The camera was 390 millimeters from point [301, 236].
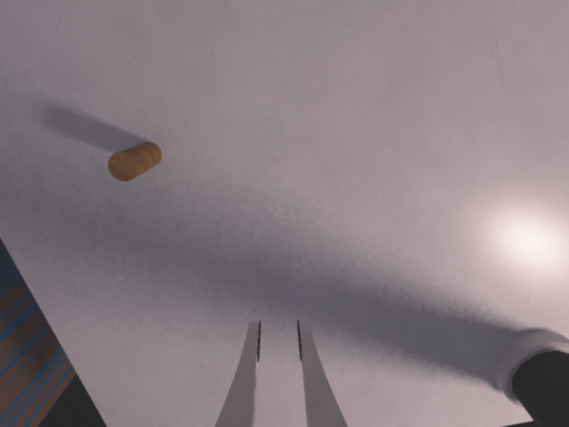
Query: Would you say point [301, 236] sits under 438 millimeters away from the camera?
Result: yep
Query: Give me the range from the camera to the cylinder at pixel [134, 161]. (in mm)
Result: 298 millimeters
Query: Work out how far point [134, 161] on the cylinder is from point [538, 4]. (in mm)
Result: 380 millimeters
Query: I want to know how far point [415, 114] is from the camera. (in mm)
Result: 347 millimeters
